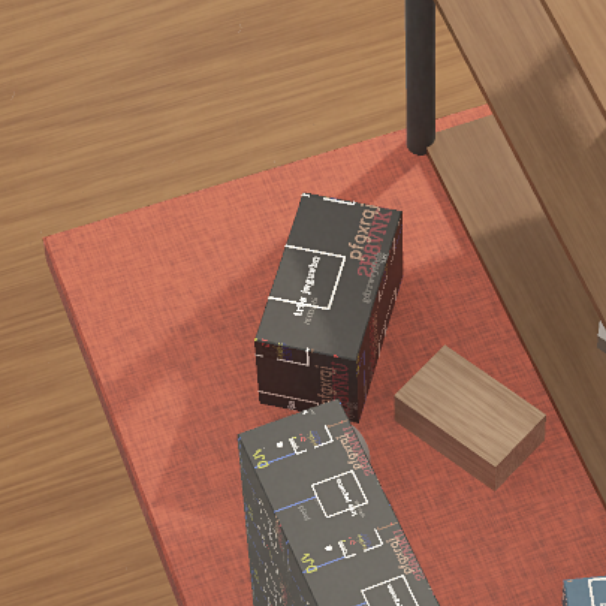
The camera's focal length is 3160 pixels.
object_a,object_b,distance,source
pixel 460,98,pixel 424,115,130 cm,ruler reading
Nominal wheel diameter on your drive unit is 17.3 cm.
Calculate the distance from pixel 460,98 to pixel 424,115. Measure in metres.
1.3 meters
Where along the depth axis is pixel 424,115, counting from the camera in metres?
2.5 meters
